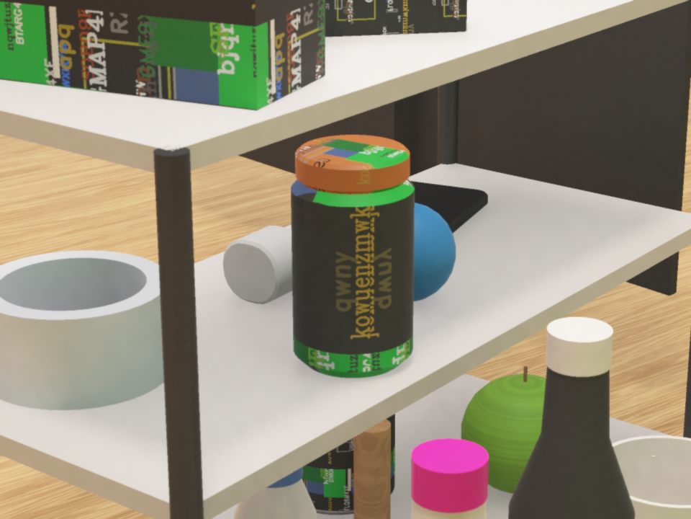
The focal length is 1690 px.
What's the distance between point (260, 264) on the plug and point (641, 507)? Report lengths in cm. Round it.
25
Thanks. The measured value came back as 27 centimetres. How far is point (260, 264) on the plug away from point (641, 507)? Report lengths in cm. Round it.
27
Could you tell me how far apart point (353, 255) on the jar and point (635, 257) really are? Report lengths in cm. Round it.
28
